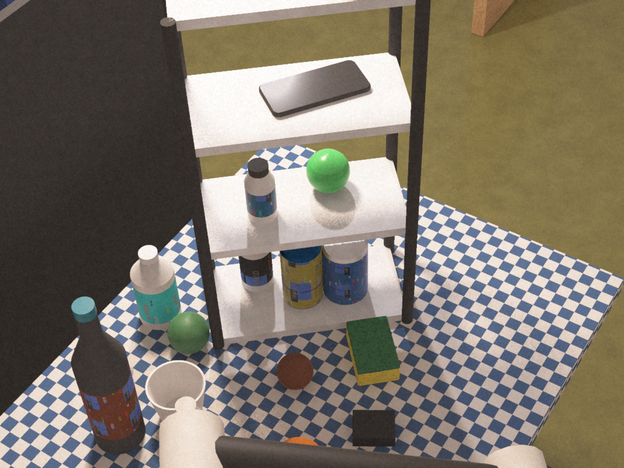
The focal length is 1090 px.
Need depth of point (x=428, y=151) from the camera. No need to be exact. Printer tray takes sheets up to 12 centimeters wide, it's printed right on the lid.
Roughly 297 centimeters
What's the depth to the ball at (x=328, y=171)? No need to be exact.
Roughly 161 centimeters
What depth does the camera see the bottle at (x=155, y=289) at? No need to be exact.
Roughly 169 centimeters
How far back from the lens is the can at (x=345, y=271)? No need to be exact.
Roughly 170 centimeters
